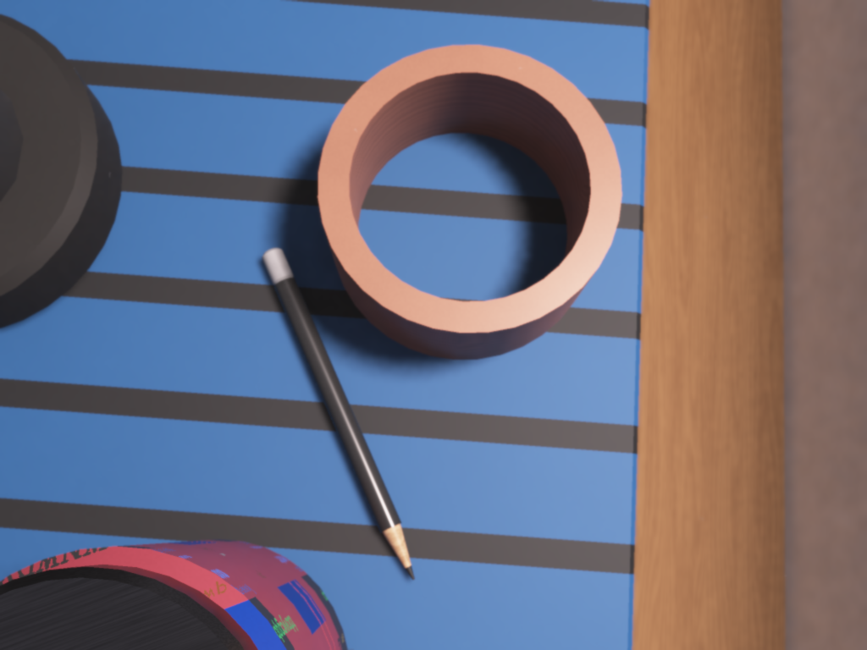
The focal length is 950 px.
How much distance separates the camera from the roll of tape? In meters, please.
0.329 m
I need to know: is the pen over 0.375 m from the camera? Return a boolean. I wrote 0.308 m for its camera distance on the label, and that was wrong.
false
